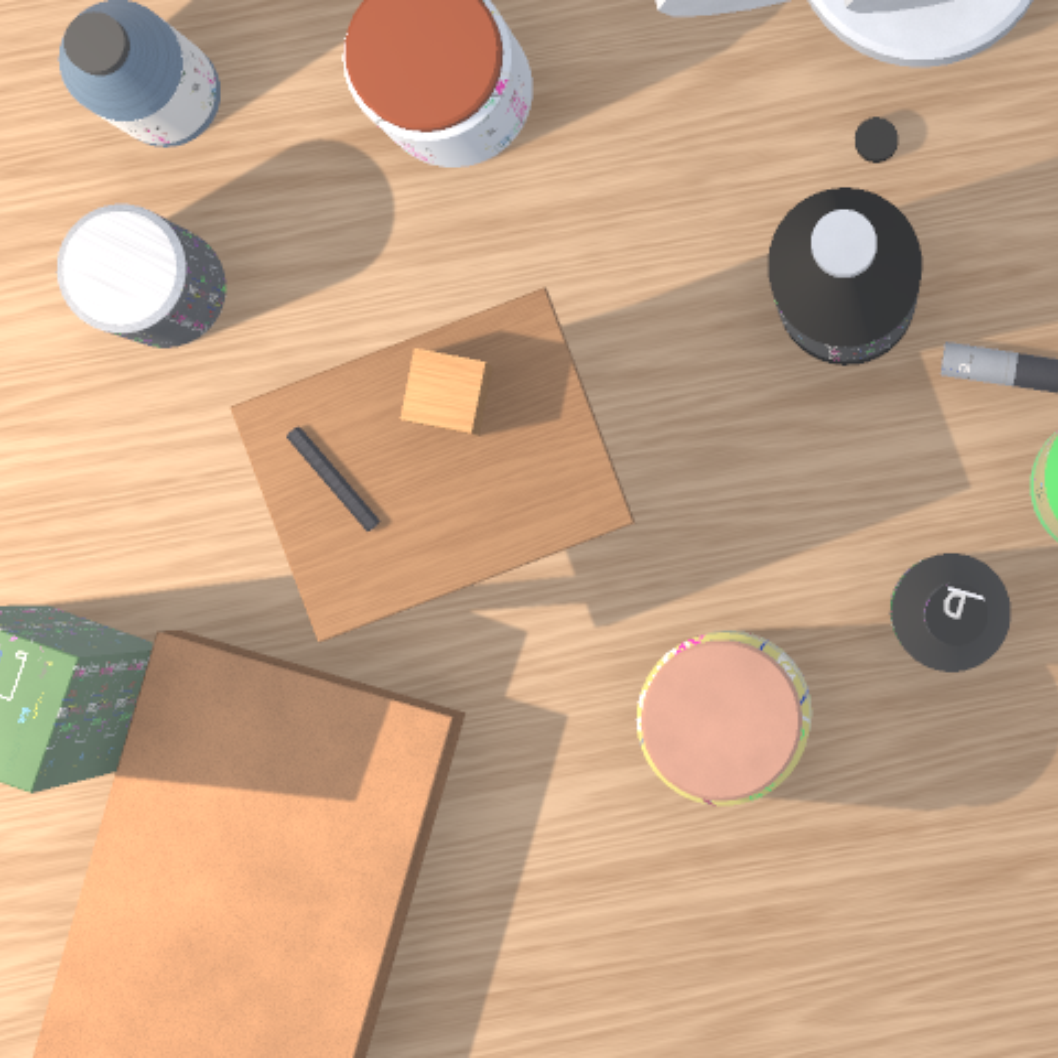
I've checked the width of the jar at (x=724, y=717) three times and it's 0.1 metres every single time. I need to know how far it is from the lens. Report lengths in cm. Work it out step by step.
Real size ≈ 10.0 cm, as given
Edges: (638, 718), (810, 718)
Apparent size = 810 − 638 = 172 px
Focal length ≈ 3520 px
Depth = focal length × real size ÷ apparent size = 3520 × 10.0 ÷ 172 = 204.7 cm
